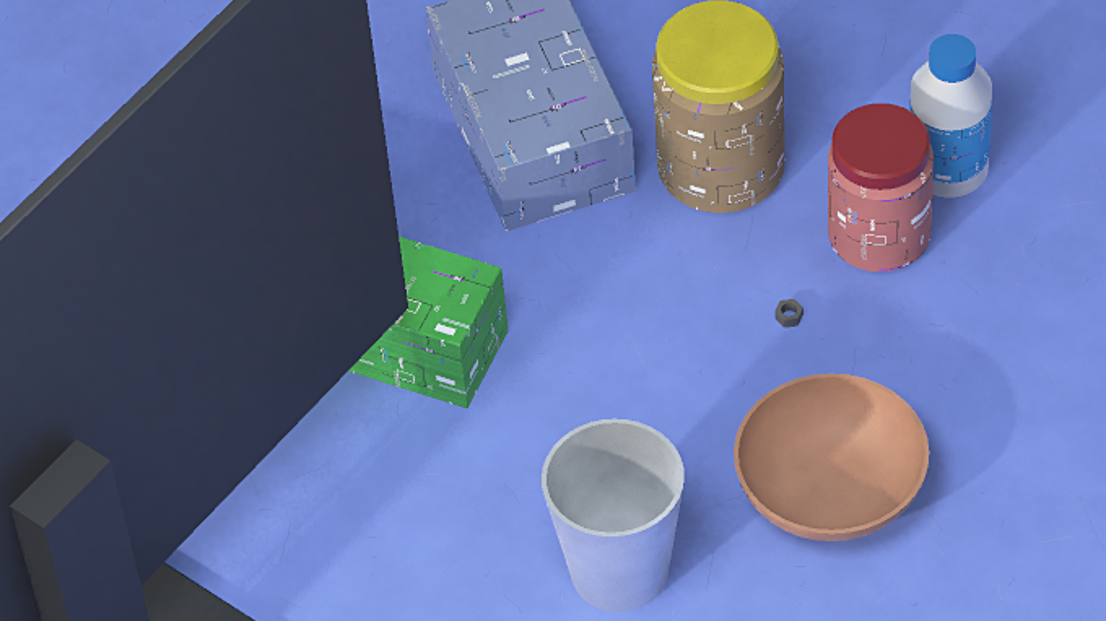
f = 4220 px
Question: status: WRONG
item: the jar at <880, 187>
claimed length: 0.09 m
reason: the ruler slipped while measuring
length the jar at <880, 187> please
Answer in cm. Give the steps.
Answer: Distance from the camera ≈ 270.4 cm
Edges: (880, 103), (880, 270)
Size in the image = 270 - 103 = 167 px
True size = distance from the camera · size in the image / focal length = 270.4 · 167 / 4220 = 10.7 cm
